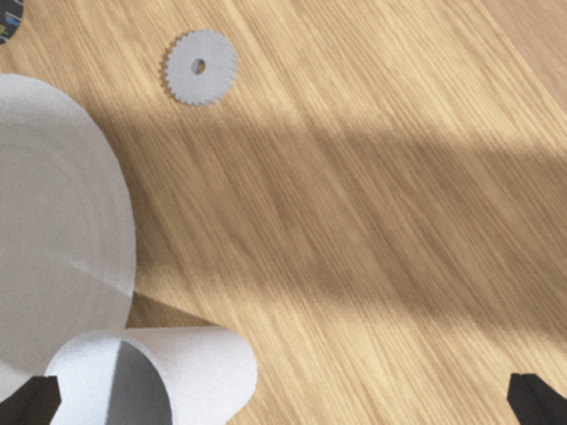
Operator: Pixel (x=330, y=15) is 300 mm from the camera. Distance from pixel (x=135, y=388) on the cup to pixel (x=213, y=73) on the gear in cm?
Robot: 17.6 centimetres
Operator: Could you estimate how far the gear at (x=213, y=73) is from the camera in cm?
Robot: 31.7 centimetres
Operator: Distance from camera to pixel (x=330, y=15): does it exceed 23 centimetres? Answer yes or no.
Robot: Yes
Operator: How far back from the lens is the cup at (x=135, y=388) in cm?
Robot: 28.2 centimetres
